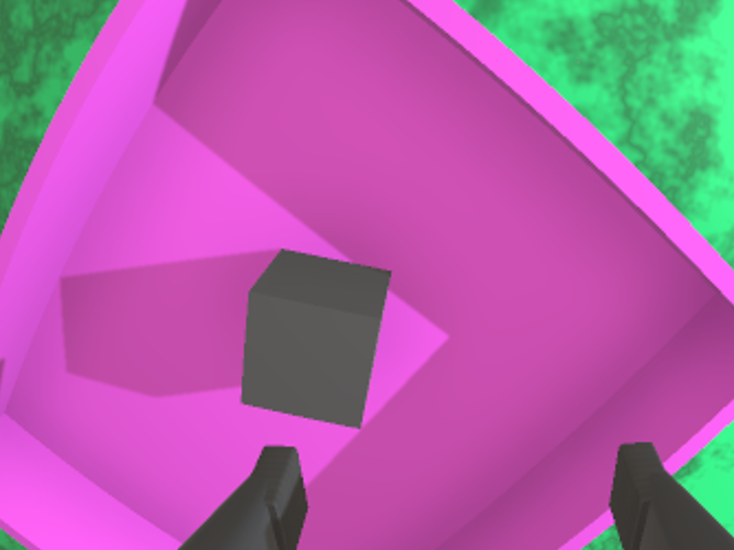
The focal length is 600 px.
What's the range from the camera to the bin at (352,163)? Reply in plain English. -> Close to 22.1 cm.
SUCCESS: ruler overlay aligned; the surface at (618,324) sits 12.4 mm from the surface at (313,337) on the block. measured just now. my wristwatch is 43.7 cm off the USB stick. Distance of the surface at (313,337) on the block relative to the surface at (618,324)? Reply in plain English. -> 12.4 mm can't be right. It looks like about 12.4 cm.
